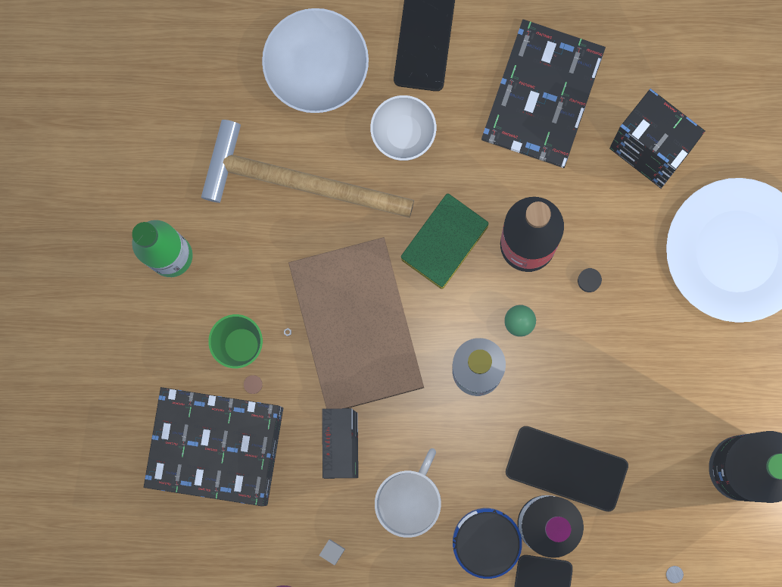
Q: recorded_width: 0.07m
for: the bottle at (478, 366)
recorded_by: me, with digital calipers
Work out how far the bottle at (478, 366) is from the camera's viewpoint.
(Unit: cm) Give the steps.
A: True size = 7.0 cm (given)
Opposite edges: (453, 366), (505, 366)
Apparent size = 505 − 453 = 52 px
Focal length ≈ 1930 px
Distance = focal length × true size / apparent size = 1930 × 7.0 / 52 = 259.8 cm
